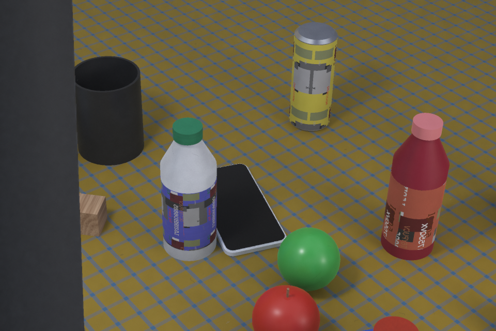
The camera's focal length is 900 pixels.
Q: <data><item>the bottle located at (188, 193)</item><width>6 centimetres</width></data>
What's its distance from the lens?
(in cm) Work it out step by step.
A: Actual size = 6.0 cm, as given
Edge pixels: (161, 189), (216, 189)
Size in pixels = 216 - 161 = 55 px
Depth = focal length * actual size / size in pixels = 900 * 6.0 / 55 = 98.2 cm
